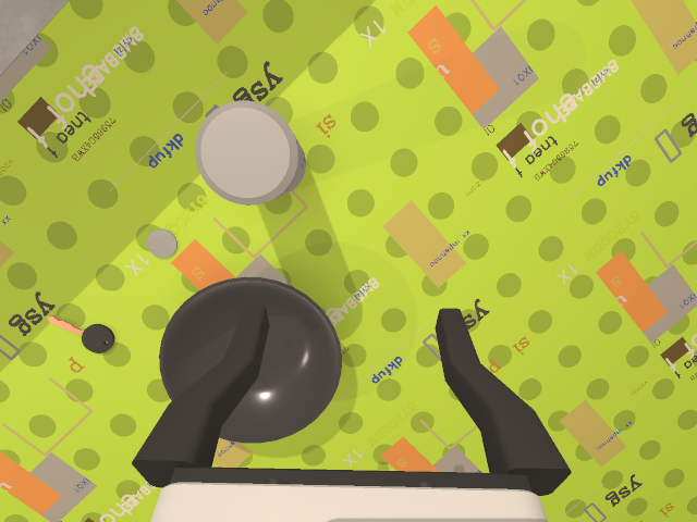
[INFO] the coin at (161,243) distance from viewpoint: 336 mm
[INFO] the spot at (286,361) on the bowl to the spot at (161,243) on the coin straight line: 153 mm
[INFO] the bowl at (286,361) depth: 365 mm
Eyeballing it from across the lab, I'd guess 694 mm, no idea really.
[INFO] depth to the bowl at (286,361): 365 mm
